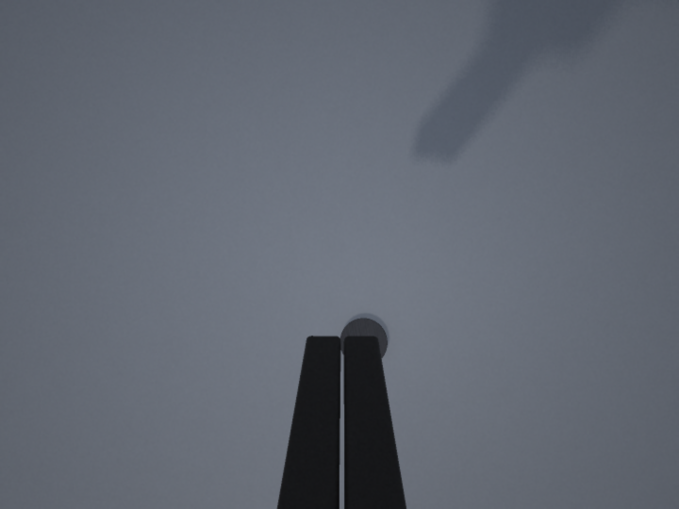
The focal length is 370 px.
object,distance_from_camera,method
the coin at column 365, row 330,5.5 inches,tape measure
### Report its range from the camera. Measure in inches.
5.5 inches

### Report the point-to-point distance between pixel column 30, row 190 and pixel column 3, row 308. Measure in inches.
~2.1 inches

